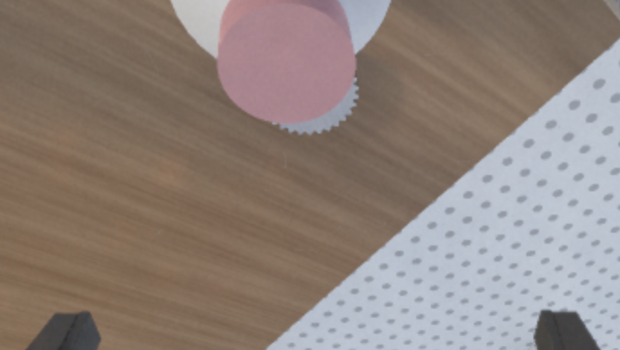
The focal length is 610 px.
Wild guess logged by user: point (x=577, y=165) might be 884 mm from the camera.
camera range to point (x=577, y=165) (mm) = 1267
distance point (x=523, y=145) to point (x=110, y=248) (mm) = 1023
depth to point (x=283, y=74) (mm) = 136
